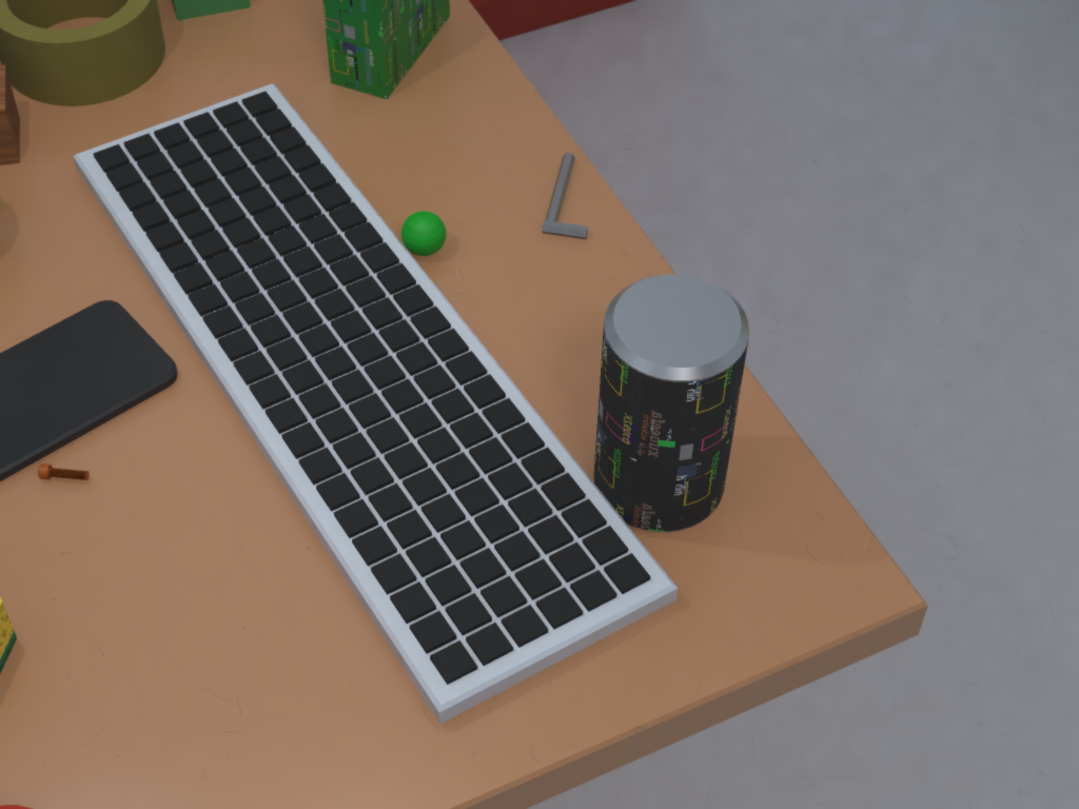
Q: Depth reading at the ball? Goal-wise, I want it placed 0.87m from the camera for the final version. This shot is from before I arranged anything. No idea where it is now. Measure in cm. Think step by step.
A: Real span ≈ 2.4 cm
Endpoints: (401, 233), (445, 233)
Span in the image = 445 - 401 = 44 px
Focal length ≈ 1720 px
Distance from the camera = focal length × real span / span in the image = 1720 × 2.4 / 44 = 93.8 cm
